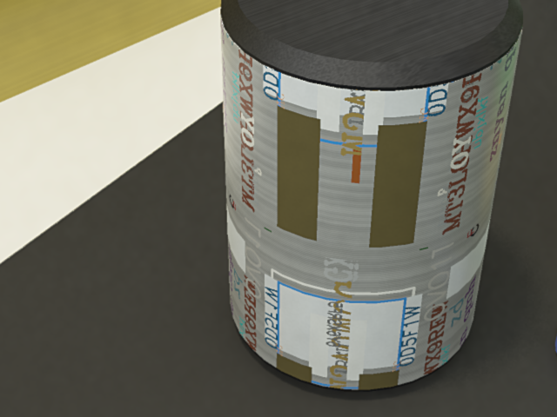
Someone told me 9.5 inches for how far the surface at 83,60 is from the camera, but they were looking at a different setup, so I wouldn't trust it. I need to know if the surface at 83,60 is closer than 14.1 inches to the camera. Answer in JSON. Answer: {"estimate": false}
